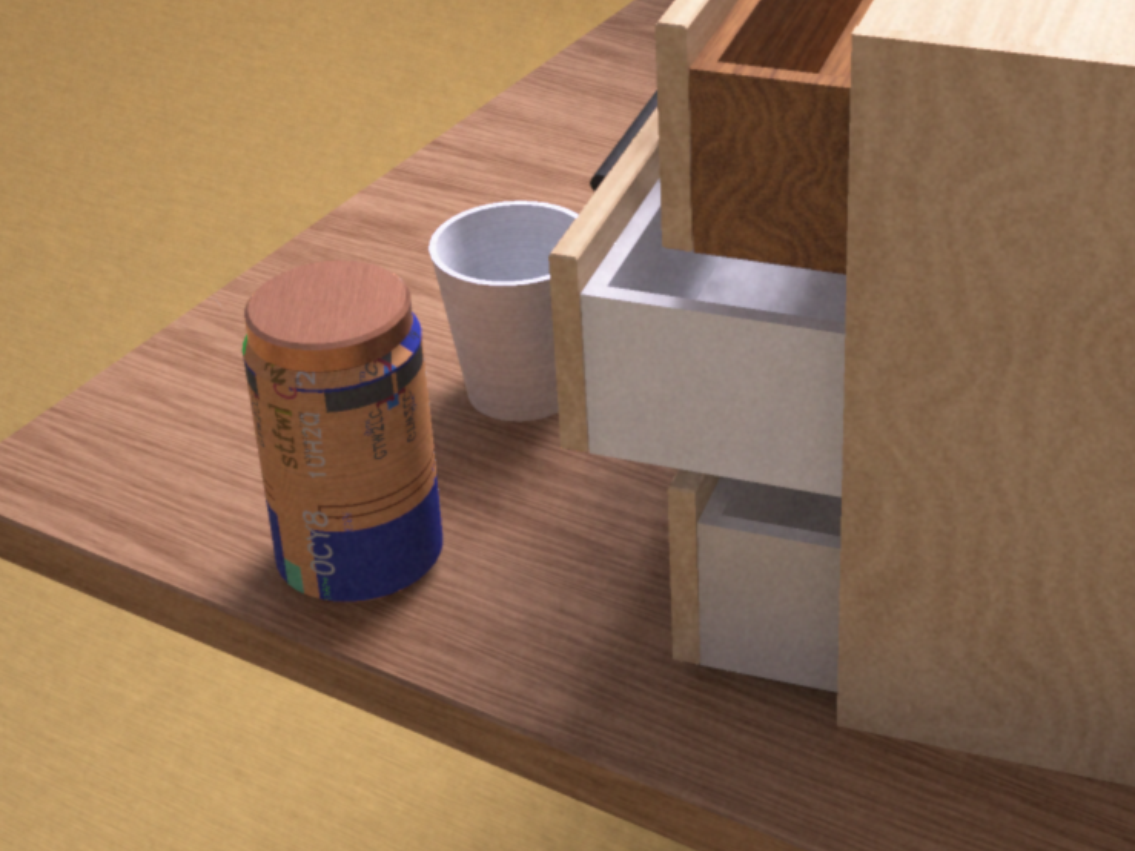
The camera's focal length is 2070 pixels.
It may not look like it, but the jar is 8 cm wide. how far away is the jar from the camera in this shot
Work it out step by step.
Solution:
Actual span = 8.0 cm (your figure)
Edge pixels: (256, 440), (430, 422)
Span in the image = √((430 − 256)² + (440 − 422)²) = 175 px
Distance from the camera = focal length × actual span ÷ span in the image = 2070 × 8.0 ÷ 175 = 94.6 cm
